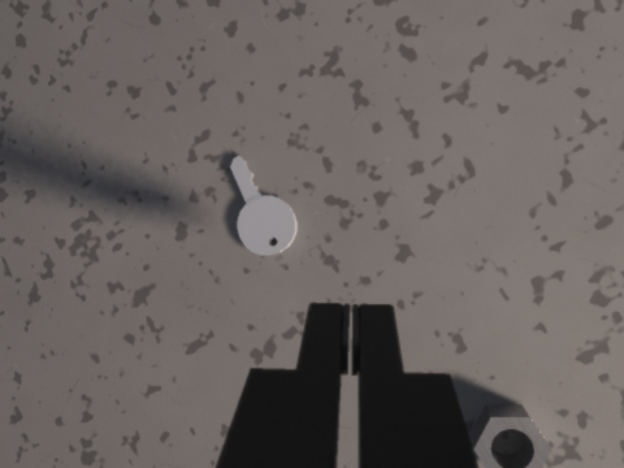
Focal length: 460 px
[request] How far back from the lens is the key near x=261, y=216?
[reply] 207 mm
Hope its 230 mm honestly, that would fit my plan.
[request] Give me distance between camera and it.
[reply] 207 mm
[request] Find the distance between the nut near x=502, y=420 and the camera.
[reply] 176 mm
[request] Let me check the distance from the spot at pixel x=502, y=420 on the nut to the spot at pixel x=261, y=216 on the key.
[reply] 131 mm
